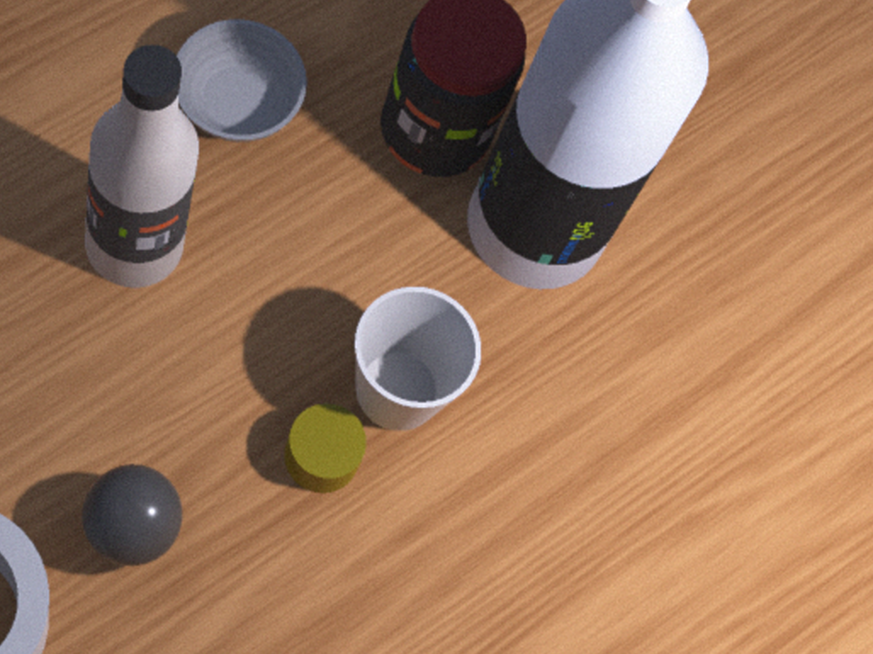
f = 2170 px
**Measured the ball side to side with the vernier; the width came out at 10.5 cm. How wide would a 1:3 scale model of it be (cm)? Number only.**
3.5

